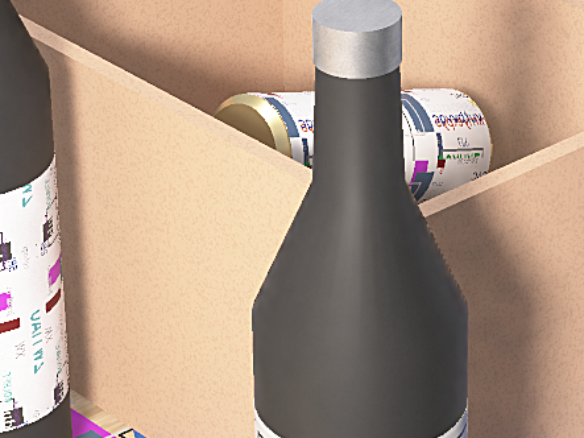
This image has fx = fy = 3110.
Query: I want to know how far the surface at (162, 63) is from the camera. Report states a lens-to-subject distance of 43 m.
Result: About 1.47 m, going by the photo. Is 43 m a typo?
